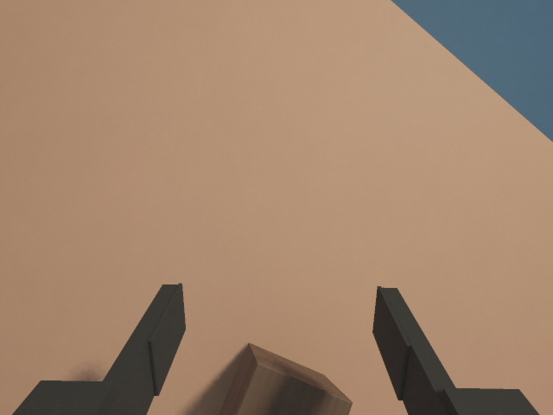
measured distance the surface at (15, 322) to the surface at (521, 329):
8.9 in
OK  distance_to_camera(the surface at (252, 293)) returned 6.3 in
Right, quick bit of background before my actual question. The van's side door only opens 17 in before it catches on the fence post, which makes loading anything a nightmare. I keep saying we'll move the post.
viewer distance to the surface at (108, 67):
6.6 in
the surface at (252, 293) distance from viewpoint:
6.3 in
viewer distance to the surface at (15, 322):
5.7 in
